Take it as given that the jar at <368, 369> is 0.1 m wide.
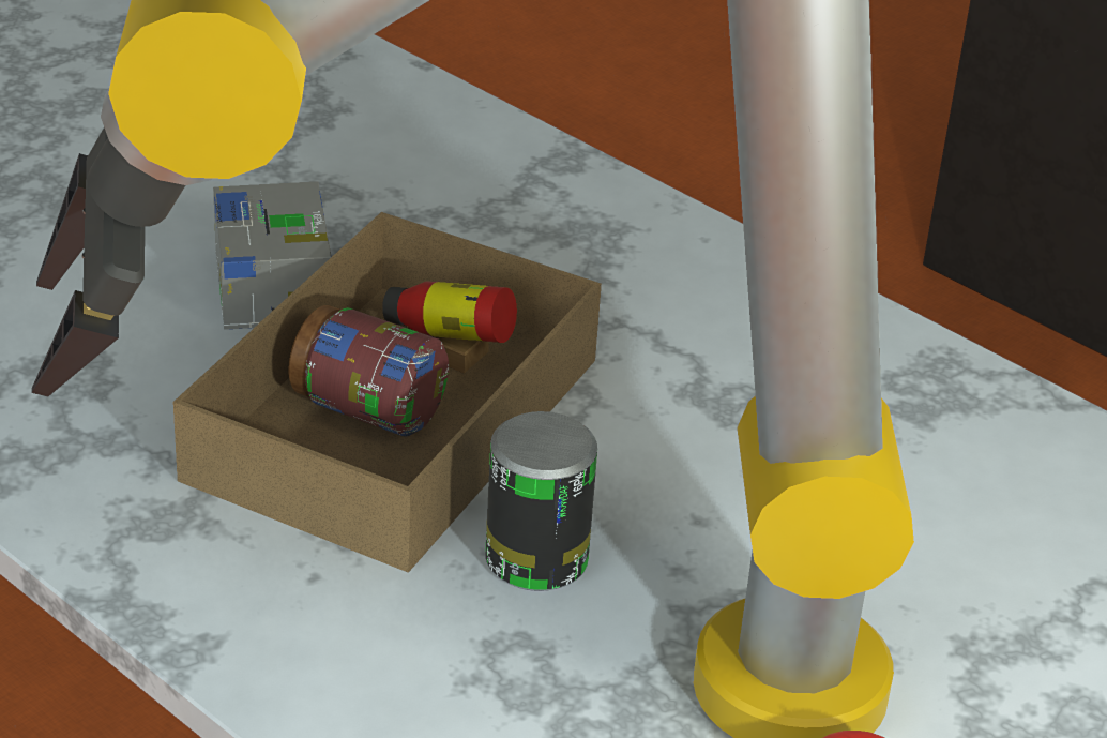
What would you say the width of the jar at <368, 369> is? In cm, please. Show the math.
Real size ≈ 10.0 cm, as given
So the width is 10.0 cm.
